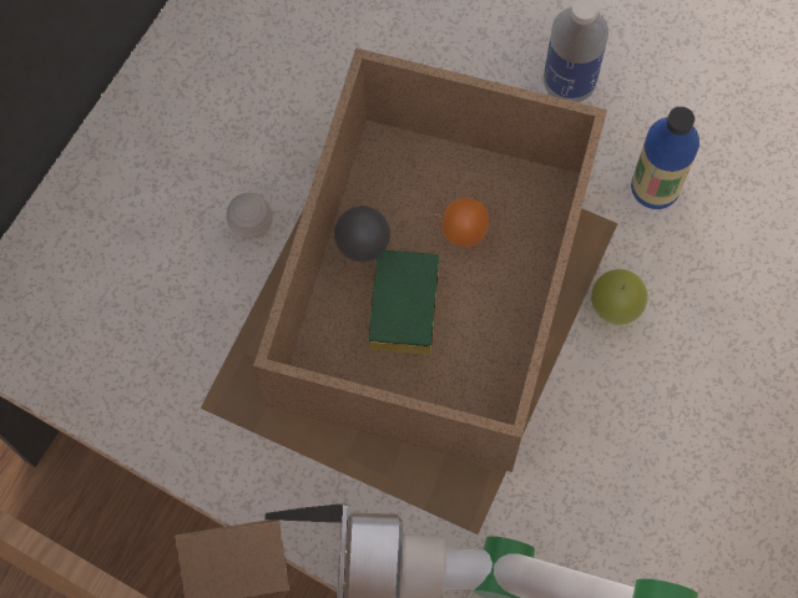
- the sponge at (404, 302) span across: 7 centimetres
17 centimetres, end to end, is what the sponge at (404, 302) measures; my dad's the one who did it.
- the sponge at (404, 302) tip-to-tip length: 17 centimetres
